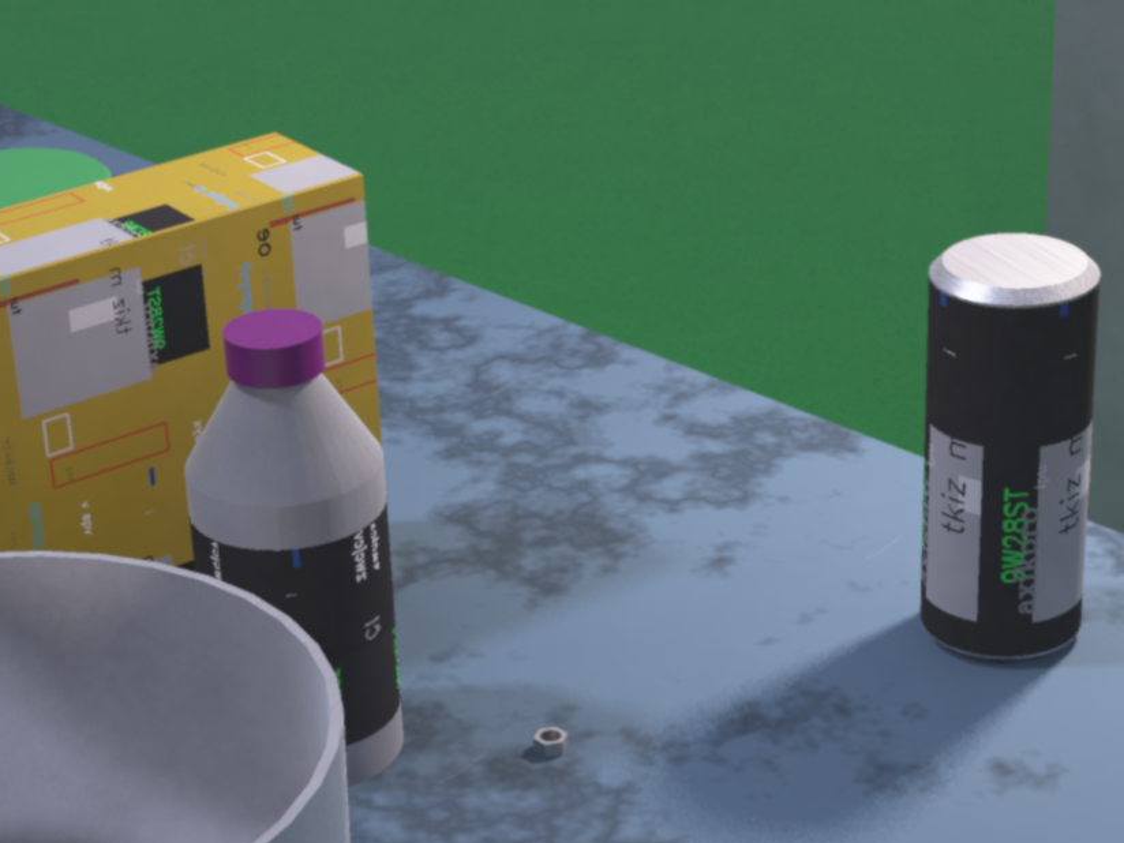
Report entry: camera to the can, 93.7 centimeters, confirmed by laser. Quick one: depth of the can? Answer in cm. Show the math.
Distance from the camera = 93.7 cm (given)
There's nothing to calculate: the depth is 93.7 cm.
